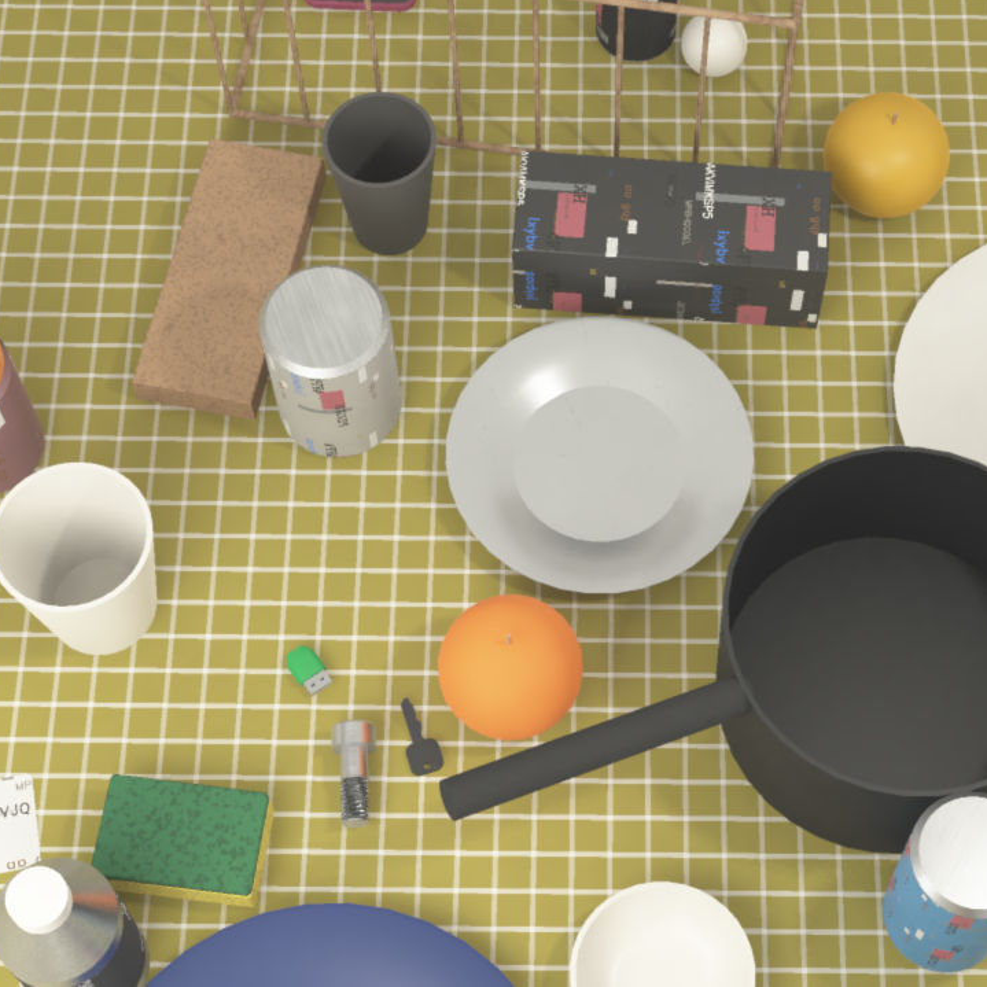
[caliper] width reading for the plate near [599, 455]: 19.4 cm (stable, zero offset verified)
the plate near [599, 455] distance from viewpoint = 149.2 cm.
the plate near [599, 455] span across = 19.4 cm.
